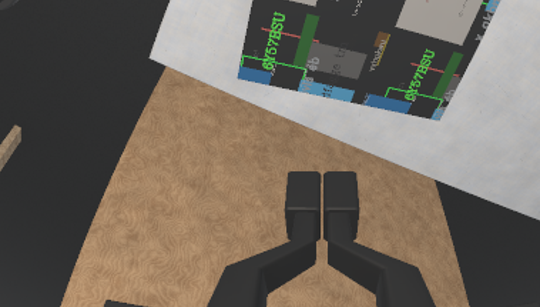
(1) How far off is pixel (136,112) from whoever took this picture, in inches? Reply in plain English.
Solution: Depth: 53 inches.
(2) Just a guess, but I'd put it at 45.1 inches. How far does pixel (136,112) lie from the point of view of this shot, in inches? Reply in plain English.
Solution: 53 inches or so.
